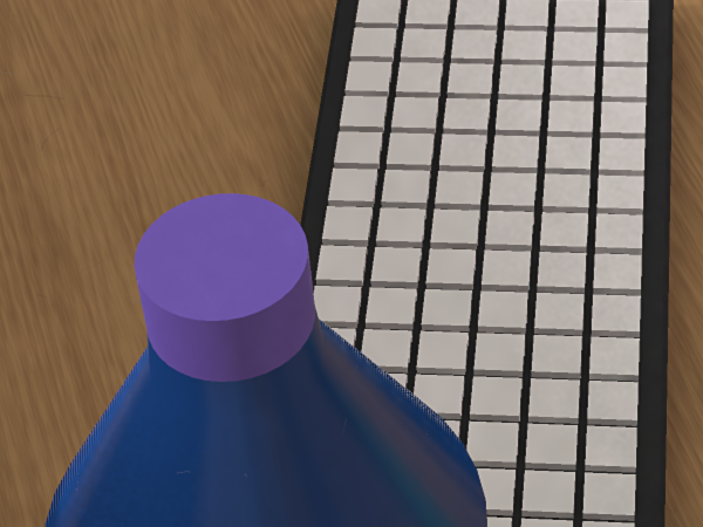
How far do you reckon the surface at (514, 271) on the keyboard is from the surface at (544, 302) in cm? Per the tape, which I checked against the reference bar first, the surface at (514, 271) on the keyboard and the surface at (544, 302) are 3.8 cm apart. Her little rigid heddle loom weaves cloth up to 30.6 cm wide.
3.8 cm.
